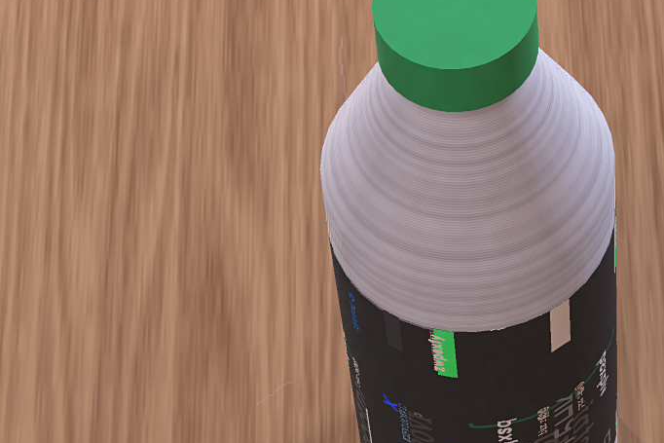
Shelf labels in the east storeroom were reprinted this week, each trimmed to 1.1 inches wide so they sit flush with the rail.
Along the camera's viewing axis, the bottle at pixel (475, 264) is 22.1 inches out.
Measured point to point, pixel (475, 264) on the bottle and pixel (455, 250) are 0.2 inches apart.
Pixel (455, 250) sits 22.1 inches from the camera.
